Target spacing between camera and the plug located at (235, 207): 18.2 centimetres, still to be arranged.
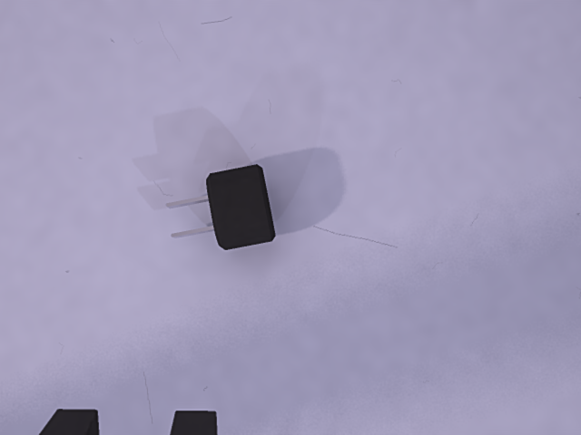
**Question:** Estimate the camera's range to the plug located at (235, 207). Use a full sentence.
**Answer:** Seen from the camera, the plug located at (235, 207) lies at a depth of 23.6 centimetres.

